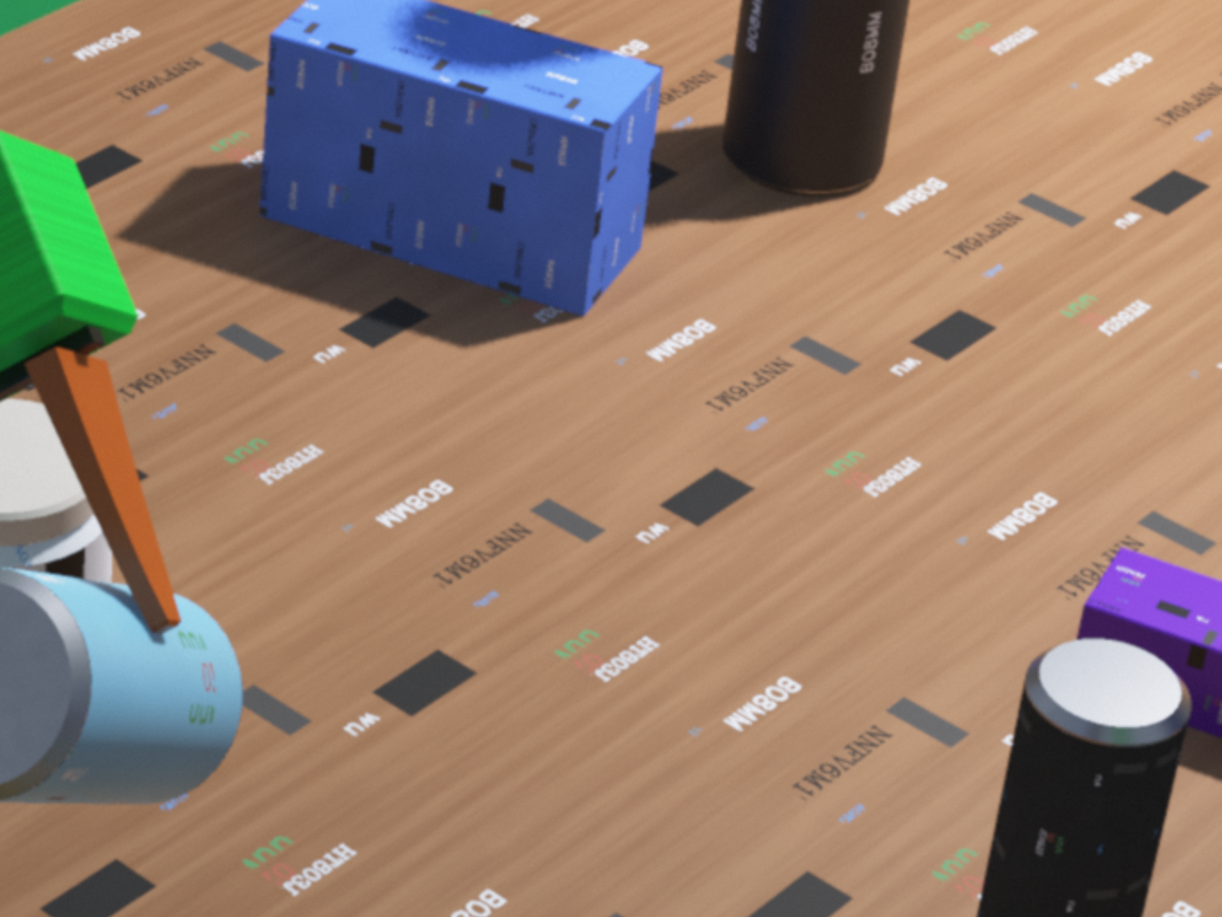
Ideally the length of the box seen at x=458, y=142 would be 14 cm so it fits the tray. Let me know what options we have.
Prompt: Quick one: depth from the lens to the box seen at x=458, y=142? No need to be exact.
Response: The depth of the box seen at x=458, y=142 is 165 cm.

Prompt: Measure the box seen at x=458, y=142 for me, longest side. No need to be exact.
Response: The span of the box seen at x=458, y=142 along its longest direction is 17 cm.

